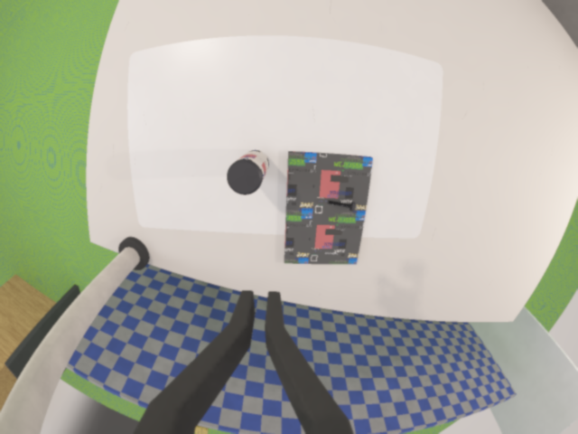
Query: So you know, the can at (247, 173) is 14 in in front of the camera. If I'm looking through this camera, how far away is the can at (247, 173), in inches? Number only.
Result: 14
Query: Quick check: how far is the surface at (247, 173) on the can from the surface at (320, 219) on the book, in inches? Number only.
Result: 9
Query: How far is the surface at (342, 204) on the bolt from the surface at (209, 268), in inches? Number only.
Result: 14
